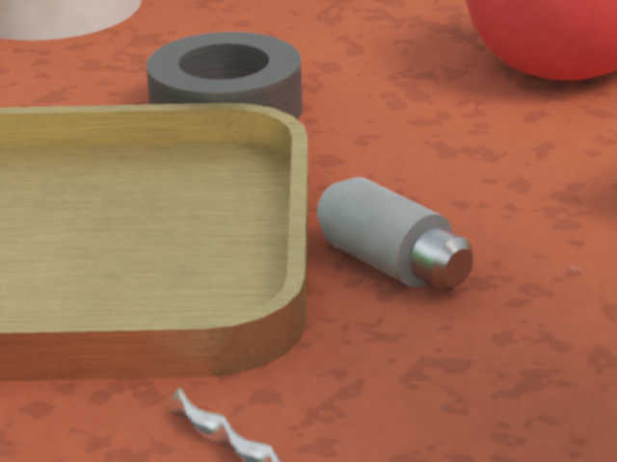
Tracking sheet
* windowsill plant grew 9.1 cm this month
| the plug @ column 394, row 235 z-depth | 57.1 cm |
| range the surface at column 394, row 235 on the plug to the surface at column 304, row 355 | 4.8 cm |
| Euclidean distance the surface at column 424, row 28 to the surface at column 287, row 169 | 13.7 cm |
